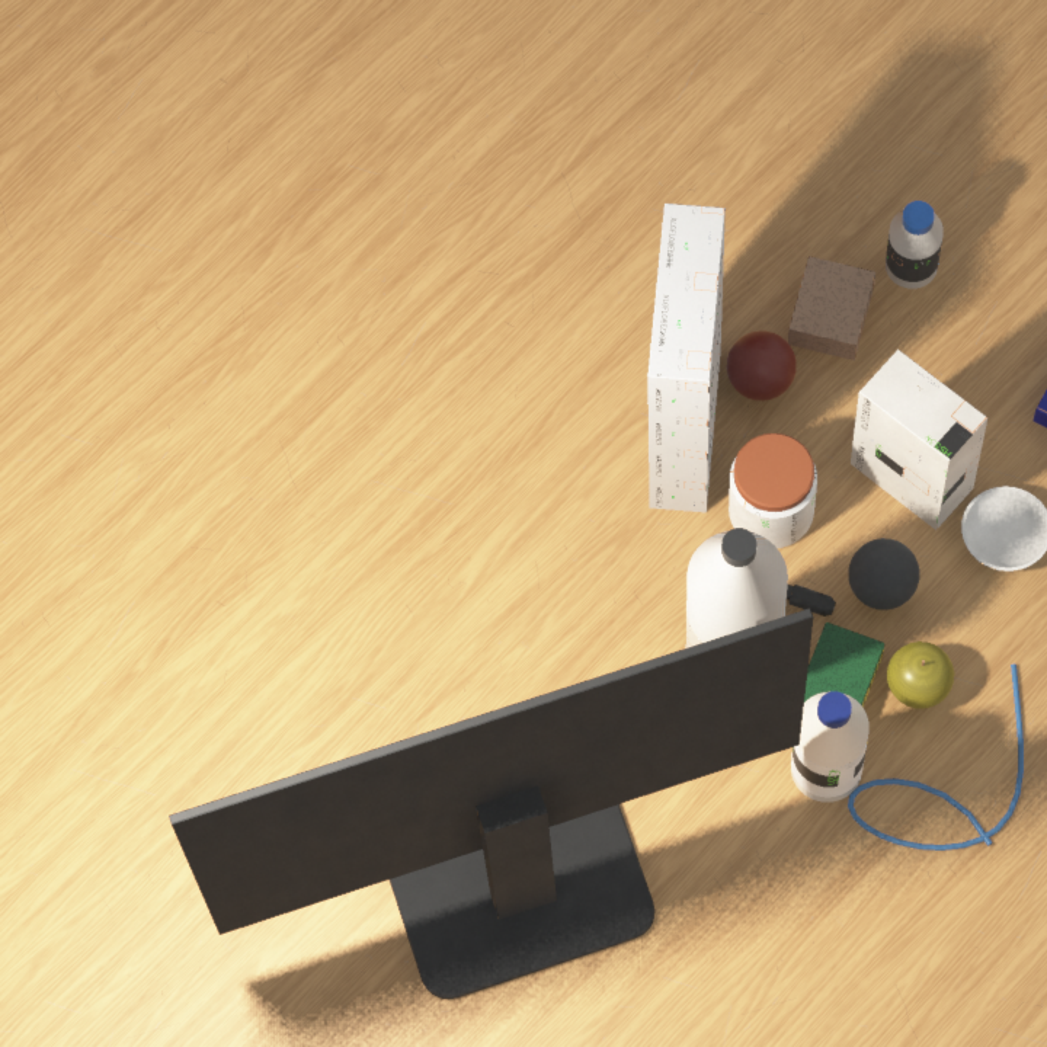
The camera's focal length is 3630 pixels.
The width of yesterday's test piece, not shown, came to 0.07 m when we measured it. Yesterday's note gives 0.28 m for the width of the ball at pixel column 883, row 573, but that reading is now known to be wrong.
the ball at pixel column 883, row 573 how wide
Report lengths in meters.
0.06 m

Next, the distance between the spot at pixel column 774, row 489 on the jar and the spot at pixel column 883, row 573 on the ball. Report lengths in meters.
0.13 m

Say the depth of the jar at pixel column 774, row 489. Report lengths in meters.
3.33 m

